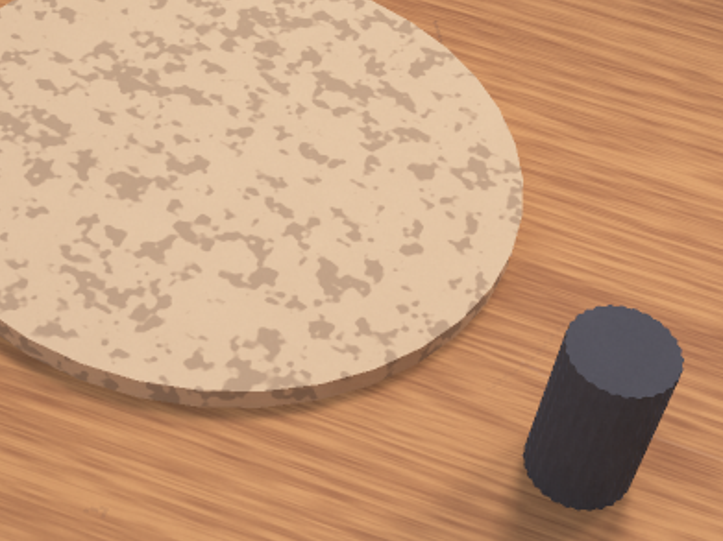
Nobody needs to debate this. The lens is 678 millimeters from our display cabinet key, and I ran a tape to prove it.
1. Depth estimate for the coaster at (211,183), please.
Estimated at 265 millimeters.
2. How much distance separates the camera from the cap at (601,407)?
218 millimeters or so.
